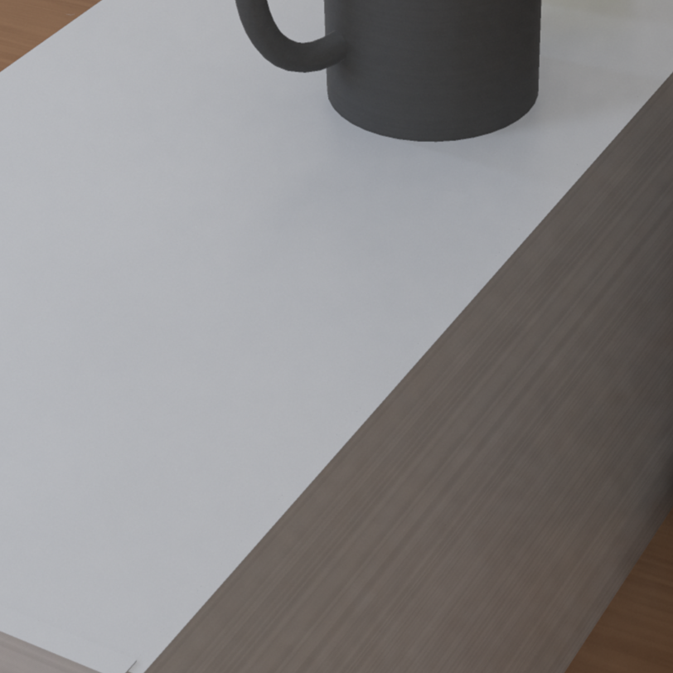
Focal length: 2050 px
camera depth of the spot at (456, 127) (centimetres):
67.5
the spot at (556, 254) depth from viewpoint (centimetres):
65.7
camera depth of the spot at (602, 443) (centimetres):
75.9
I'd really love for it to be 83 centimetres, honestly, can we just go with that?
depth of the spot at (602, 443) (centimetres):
75.9
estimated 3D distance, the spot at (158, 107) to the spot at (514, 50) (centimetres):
12.4
